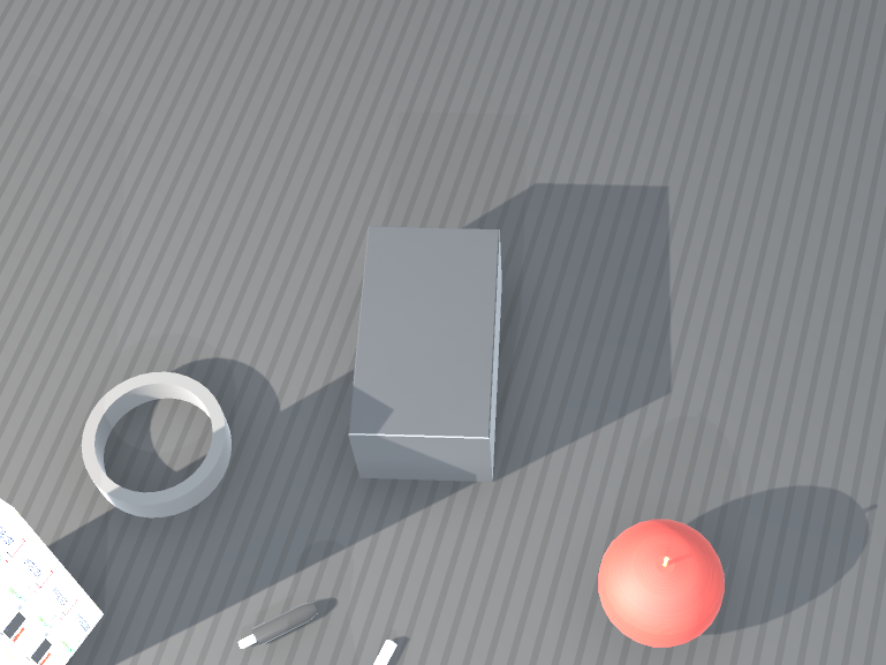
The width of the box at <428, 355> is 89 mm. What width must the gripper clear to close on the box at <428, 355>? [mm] 89 mm
